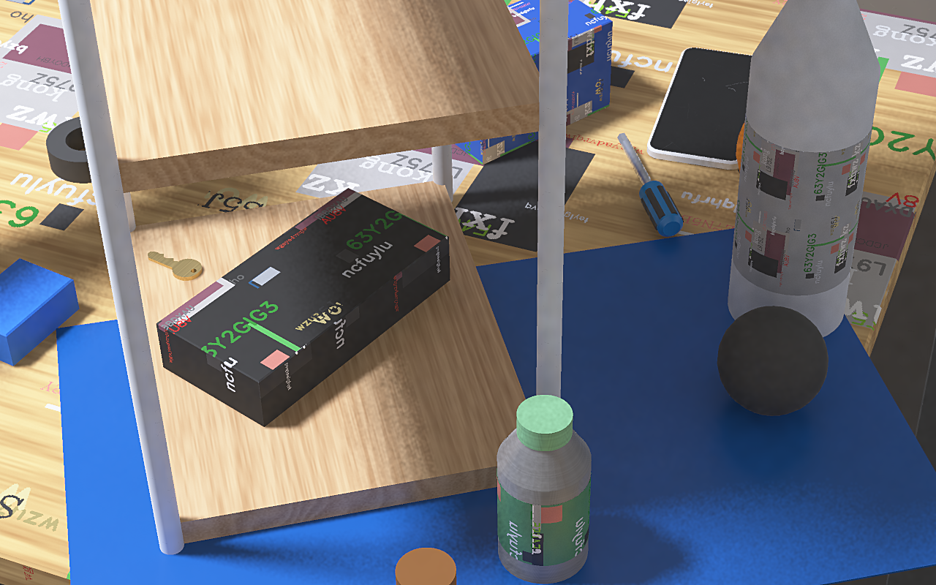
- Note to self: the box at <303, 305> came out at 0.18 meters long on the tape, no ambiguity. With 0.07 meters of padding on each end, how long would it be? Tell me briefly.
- That would be 0.32 meters.
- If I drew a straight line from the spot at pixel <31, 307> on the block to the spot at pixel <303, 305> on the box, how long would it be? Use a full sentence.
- From the spot at pixel <31, 307> on the block to the spot at pixel <303, 305> on the box it is 0.186 meters.
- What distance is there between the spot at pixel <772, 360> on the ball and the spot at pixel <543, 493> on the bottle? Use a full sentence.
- The 3D distance between the spot at pixel <772, 360> on the ball and the spot at pixel <543, 493> on the bottle comes to 0.185 meters.
